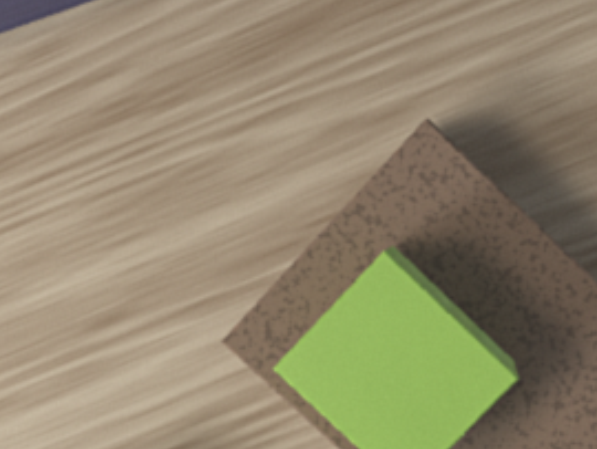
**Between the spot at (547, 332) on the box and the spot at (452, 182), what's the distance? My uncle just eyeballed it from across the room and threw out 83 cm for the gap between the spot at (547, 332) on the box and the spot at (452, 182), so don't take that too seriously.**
approx 4.7 cm

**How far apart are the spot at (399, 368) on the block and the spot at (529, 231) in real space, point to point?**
Close to 5.2 cm.

